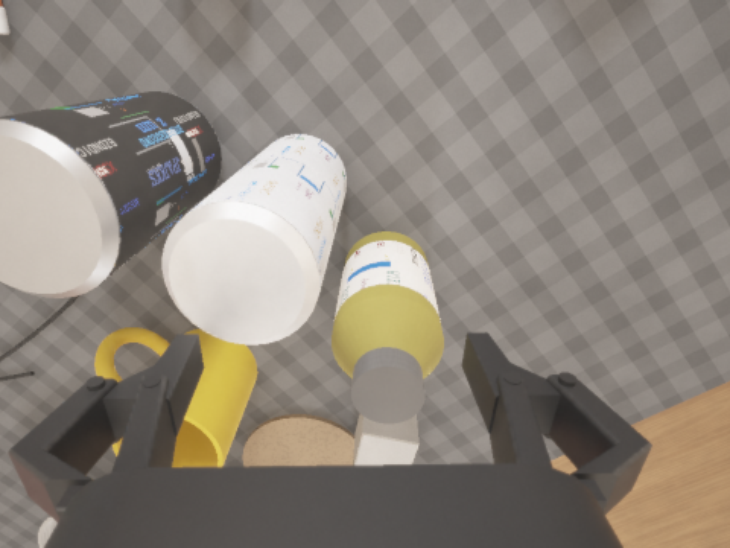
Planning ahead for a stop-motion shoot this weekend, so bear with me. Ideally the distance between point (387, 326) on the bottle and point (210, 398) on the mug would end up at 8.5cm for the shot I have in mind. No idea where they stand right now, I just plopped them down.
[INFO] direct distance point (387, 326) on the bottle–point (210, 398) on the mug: 13.2cm
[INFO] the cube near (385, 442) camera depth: 30.1cm
